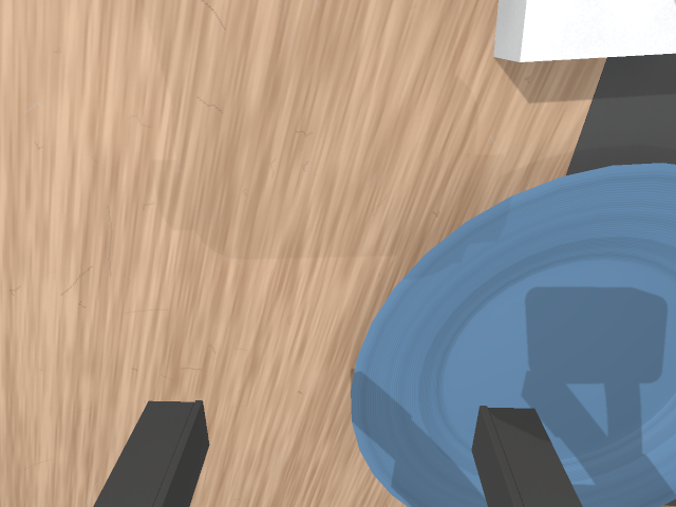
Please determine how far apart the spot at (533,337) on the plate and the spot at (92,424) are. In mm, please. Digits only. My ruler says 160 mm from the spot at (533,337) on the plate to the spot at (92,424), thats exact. 160
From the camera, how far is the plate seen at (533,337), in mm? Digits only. 163
